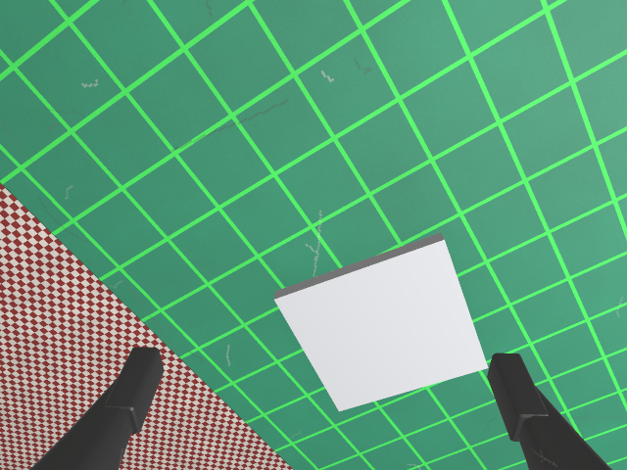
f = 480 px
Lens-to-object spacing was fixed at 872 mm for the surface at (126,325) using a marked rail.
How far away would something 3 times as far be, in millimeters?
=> It works out to 2616 mm.
